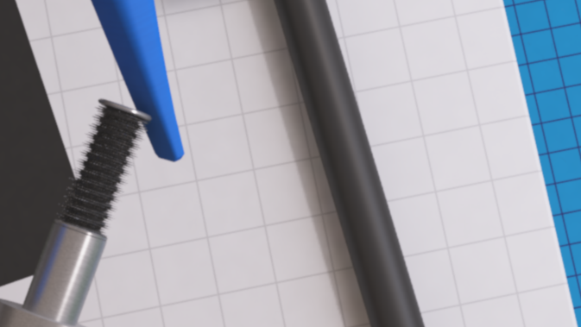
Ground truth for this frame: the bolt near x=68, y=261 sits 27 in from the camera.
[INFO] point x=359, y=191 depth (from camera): 38.4 in.
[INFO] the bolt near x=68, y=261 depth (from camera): 27 in.
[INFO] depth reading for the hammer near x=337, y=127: 38.6 in.
